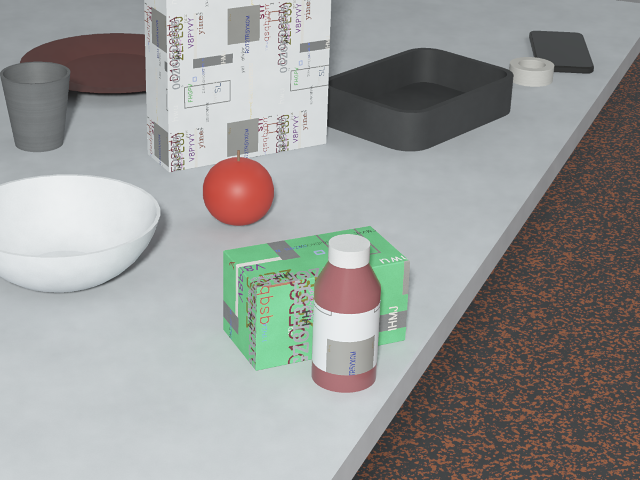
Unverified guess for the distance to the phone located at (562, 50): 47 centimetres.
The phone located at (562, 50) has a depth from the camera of 179 centimetres.
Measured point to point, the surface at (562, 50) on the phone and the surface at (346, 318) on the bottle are 85.4 centimetres apart.
